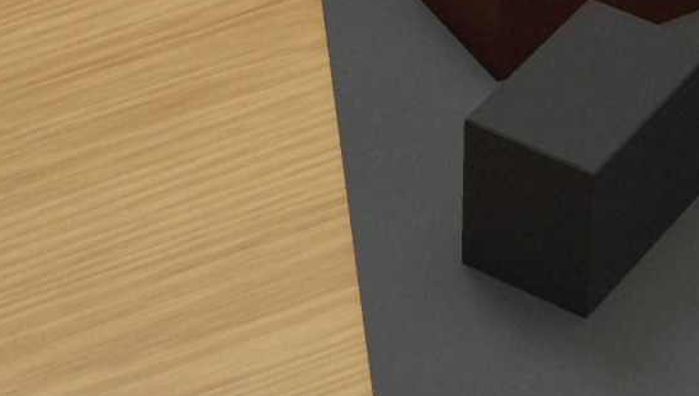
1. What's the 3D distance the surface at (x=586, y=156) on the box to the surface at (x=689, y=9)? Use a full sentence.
The 3D distance between the surface at (x=586, y=156) on the box and the surface at (x=689, y=9) comes to 6.8in.
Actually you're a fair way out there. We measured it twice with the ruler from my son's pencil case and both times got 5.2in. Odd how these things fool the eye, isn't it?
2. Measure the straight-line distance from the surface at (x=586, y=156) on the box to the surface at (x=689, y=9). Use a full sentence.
A string stretched from the surface at (x=586, y=156) on the box to the surface at (x=689, y=9) would measure 5.2in.
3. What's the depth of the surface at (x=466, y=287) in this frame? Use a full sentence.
Seen from the camera, the surface at (x=466, y=287) lies at a depth of 29.7in.
